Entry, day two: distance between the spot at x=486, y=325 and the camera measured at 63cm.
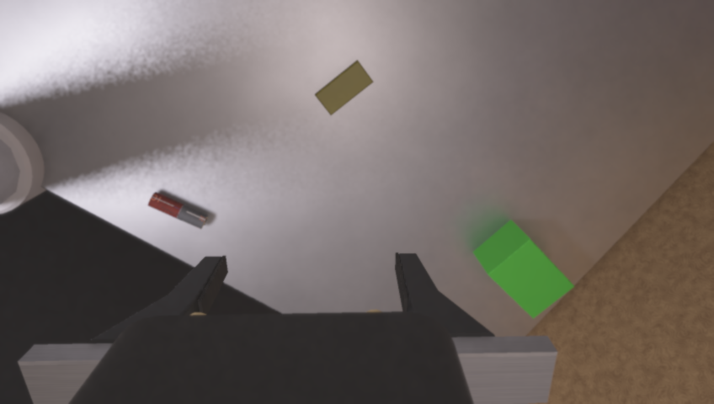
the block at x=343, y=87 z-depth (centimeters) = 48
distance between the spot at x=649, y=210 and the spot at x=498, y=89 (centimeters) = 59
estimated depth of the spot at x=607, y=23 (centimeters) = 49
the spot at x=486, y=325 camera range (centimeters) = 63
